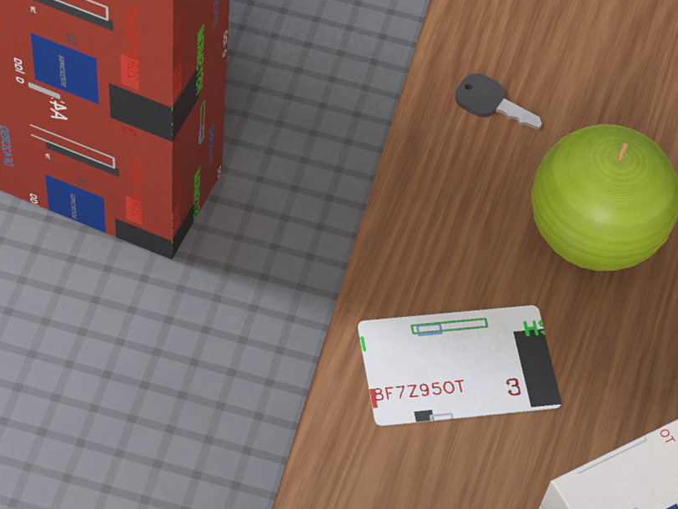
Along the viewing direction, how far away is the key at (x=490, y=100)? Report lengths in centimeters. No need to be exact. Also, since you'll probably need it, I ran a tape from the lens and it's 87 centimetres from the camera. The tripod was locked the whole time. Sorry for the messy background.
87 centimetres
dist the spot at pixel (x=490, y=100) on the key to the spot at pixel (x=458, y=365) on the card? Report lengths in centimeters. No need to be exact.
~15 centimetres
